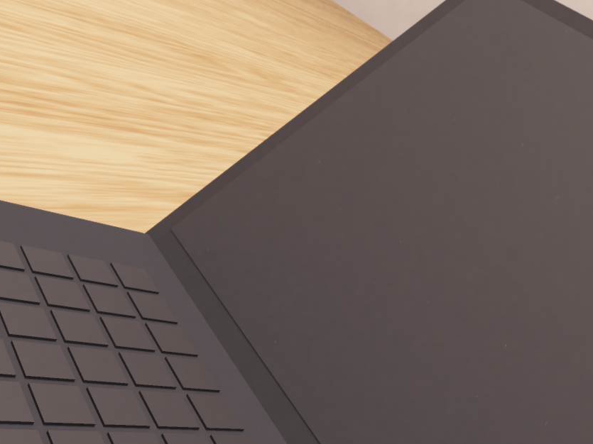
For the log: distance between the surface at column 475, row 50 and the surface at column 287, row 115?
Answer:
48.1 centimetres.
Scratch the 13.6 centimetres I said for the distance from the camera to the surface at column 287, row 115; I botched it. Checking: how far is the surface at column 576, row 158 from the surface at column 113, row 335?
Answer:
18 centimetres.
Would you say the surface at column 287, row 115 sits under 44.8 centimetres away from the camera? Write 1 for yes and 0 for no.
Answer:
0
